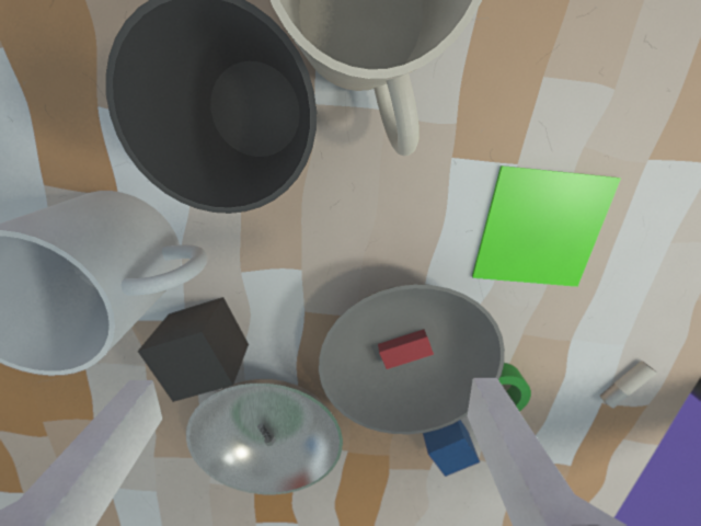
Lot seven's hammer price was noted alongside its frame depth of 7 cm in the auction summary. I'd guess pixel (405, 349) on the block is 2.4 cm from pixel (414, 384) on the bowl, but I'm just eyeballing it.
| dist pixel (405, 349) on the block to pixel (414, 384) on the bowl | 4.5 cm |
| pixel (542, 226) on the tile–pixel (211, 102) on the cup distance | 25.2 cm |
